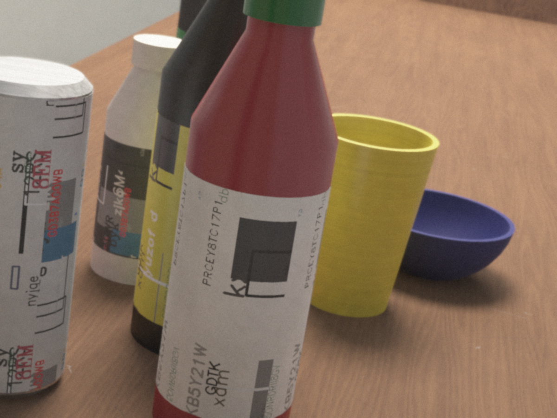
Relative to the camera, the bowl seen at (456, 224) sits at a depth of 714 millimetres.
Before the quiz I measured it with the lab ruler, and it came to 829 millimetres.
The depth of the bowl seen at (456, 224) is 829 millimetres.
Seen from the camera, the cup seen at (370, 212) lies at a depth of 664 millimetres.
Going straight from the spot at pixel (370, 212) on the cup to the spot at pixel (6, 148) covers 248 millimetres.
